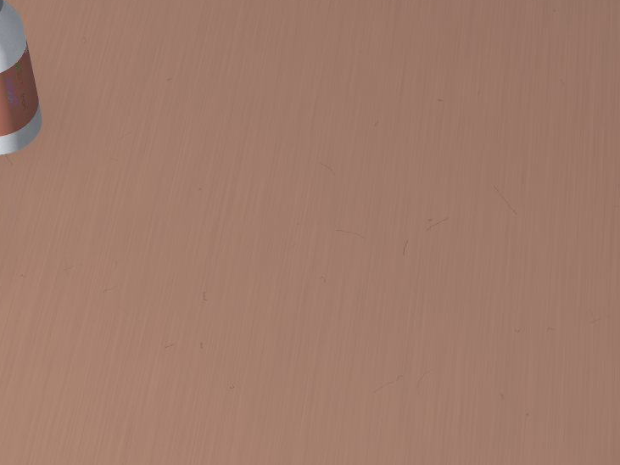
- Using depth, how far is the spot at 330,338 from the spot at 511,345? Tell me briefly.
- ~90 millimeters
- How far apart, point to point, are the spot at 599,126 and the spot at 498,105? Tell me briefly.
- About 56 millimeters, straight-line.
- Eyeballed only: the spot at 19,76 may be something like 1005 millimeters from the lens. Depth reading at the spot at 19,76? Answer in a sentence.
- It's 929 millimeters away.
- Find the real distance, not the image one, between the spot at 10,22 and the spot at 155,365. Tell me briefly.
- Somewhere around 189 millimeters.
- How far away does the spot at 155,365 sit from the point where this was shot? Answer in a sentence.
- The depth is 883 millimeters.
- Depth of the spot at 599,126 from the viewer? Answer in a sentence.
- The depth is 970 millimeters.
